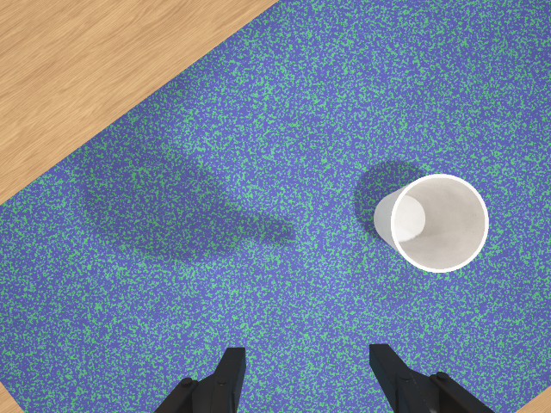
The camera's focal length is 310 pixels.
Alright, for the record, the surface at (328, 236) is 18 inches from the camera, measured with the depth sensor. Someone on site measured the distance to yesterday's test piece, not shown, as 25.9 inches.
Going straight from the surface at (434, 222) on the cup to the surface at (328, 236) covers 5.9 inches.
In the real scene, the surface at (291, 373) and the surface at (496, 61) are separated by 22 inches, point to point.
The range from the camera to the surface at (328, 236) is 18 inches.
